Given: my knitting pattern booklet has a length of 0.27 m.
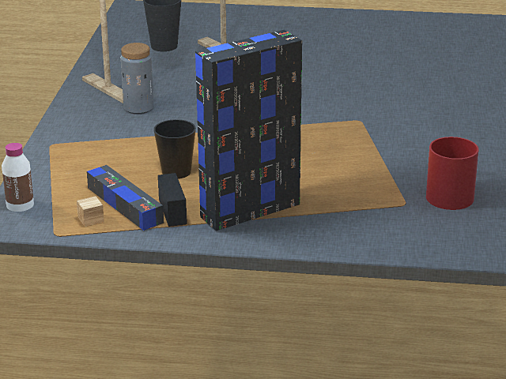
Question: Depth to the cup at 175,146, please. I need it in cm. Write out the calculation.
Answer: Actual size ≈ 7.0 cm
Endpoints: (156, 146), (193, 150)
Size in pixels = sqrt((193 - 156)^2 + (150 - 146)^2) = 37 px
Focal length ≈ 1260 px
Depth = focal length * actual size / size in pixels = 1260 * 7.0 / 37 = 238.4 cm
